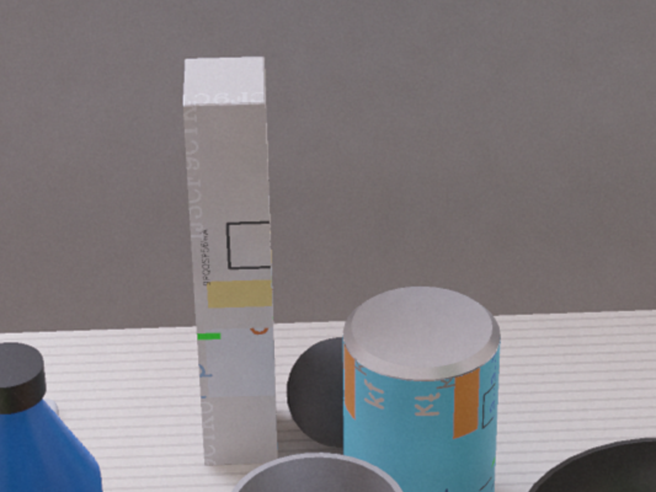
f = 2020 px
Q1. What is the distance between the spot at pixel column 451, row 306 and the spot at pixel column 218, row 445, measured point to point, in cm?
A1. The vector from the spot at pixel column 451, row 306 to the spot at pixel column 218, row 445 has a length of 15.2 centimeters.

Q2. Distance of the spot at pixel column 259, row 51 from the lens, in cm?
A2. Along the camera's viewing axis, the spot at pixel column 259, row 51 is 119.2 centimeters out.

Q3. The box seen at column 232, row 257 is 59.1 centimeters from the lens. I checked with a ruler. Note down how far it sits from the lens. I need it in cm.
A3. The depth of the box seen at column 232, row 257 is 59.1 centimeters.

